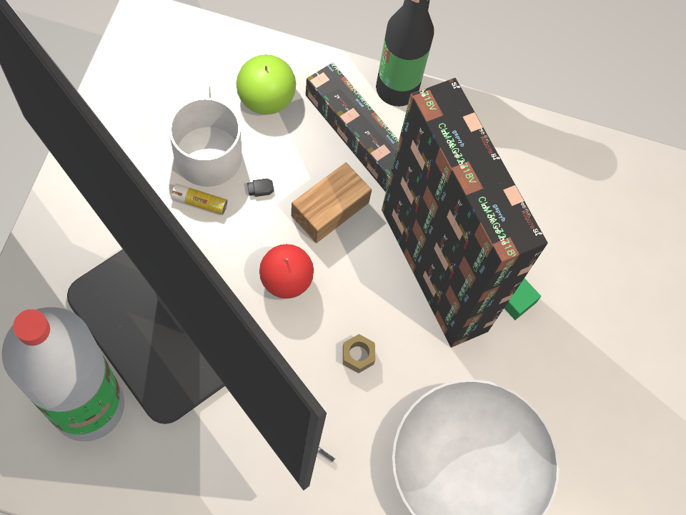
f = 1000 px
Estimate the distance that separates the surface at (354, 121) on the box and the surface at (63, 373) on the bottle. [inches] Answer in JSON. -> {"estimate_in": 21.2}
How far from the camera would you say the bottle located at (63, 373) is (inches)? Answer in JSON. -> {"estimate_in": 37.7}
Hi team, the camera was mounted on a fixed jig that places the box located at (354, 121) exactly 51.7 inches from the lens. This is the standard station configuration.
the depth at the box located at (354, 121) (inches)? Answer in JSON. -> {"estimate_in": 51.7}
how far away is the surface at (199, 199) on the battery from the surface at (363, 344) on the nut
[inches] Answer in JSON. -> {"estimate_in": 11.1}
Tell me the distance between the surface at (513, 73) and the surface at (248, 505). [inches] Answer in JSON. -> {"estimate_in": 53.6}
